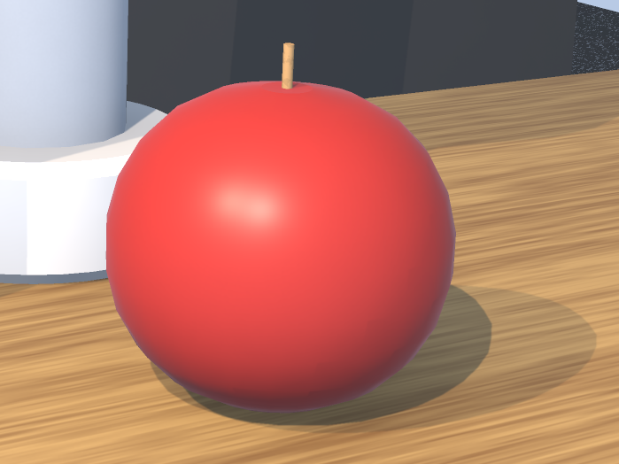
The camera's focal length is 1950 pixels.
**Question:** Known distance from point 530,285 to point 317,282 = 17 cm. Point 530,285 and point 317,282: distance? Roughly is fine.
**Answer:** The 3D distance between point 530,285 and point 317,282 comes to 17 cm.

